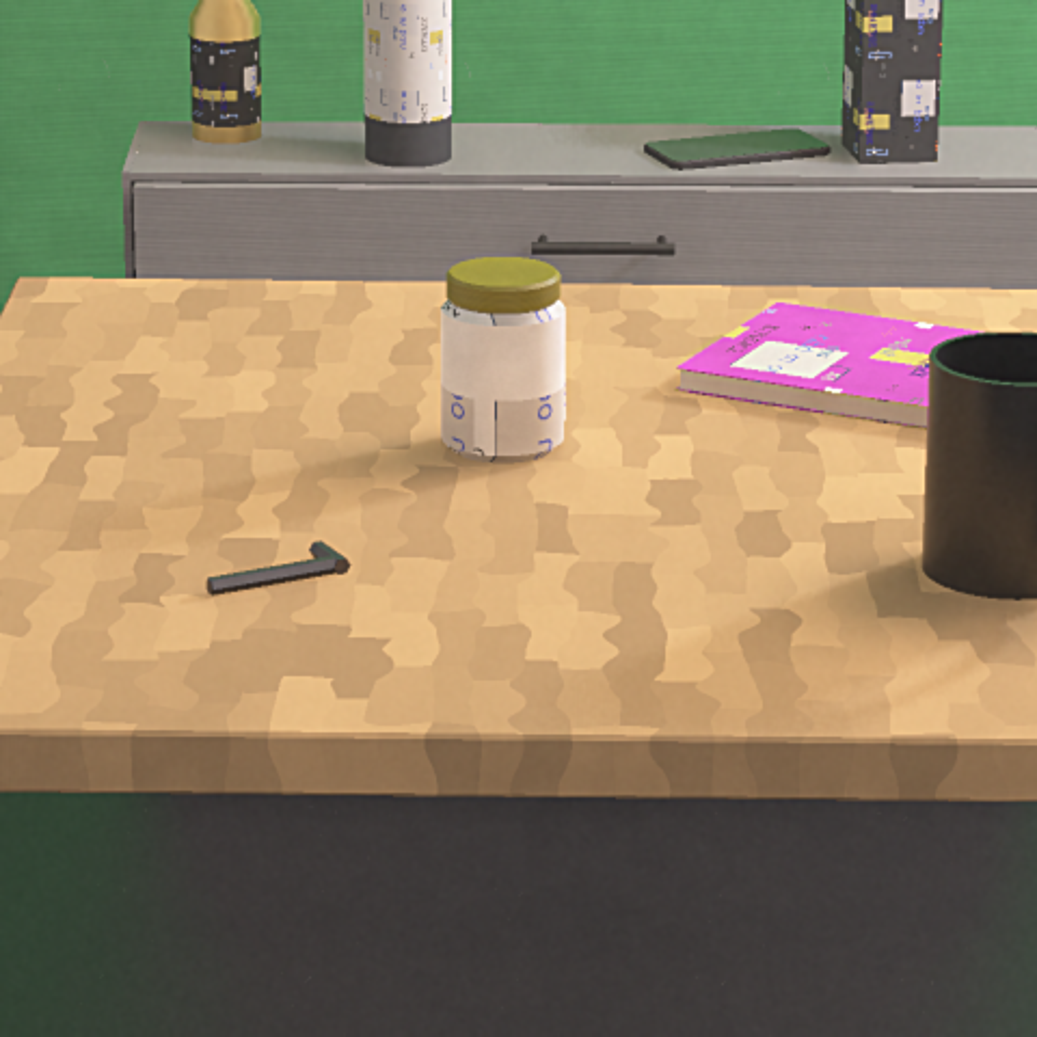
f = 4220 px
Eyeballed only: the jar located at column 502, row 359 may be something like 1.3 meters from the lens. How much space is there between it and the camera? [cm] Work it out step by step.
Actual span ≈ 6.3 cm
Edge pixels: (441, 359), (562, 359)
Apparent span = 562 − 441 = 121 px
Depth = focal length × actual span ÷ apparent span = 4220 × 6.3 ÷ 121 = 219.7 cm
